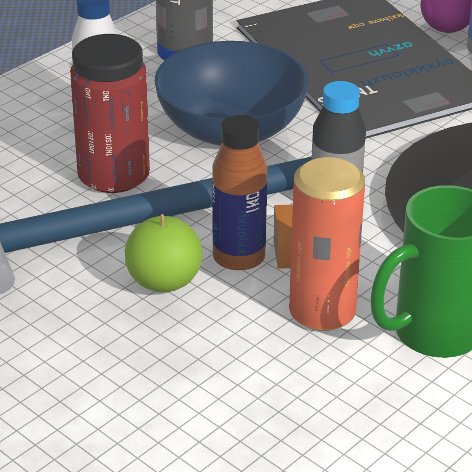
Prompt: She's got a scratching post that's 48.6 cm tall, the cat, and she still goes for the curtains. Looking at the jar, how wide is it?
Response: 6.4 cm

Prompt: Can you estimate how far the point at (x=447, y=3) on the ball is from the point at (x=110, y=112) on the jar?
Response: 43.1 cm

